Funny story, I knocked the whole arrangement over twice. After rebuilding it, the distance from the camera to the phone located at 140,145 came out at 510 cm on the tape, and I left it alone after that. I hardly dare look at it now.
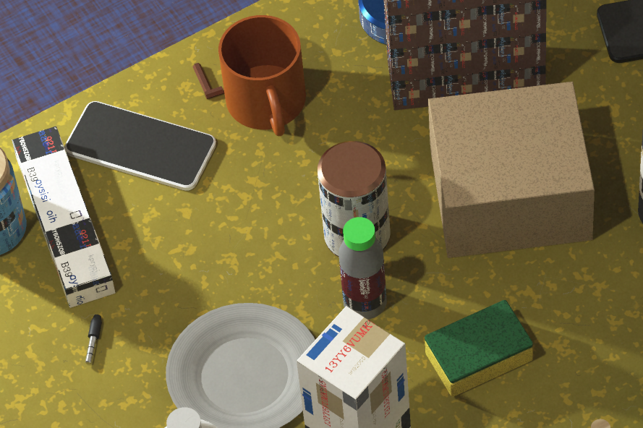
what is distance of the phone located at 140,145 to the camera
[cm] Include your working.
Distance = 510.0 cm, as given
No estimate is needed, so the answer is 510.0 cm.
